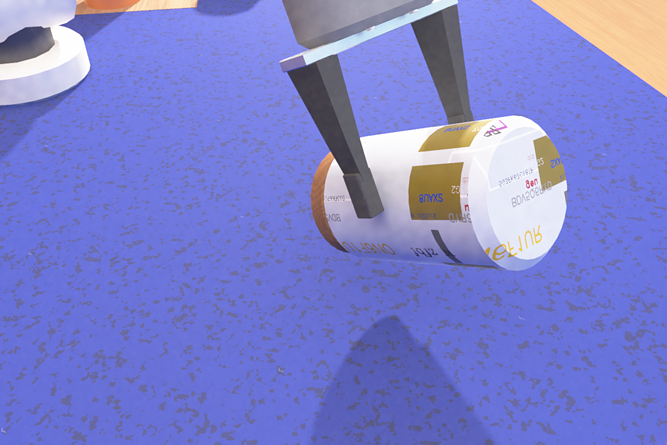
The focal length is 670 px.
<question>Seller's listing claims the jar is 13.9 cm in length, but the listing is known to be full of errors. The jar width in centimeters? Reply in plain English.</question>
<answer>Width-wise, the jar comes in at 7.5 cm.</answer>
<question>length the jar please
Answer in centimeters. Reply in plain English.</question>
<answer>The span of the jar along its longest direction is 15.1 cm.</answer>
